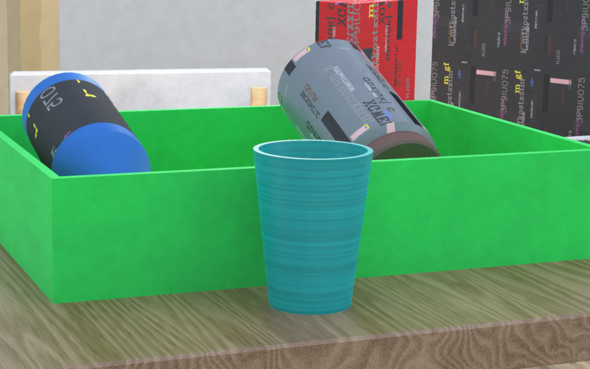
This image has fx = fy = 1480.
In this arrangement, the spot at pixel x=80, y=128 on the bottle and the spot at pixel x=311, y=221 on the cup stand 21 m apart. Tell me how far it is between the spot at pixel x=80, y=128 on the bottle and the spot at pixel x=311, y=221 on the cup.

Roughly 21 cm. The 21 m figure must have the wrong number or unit.

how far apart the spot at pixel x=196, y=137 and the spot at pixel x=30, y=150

13 cm

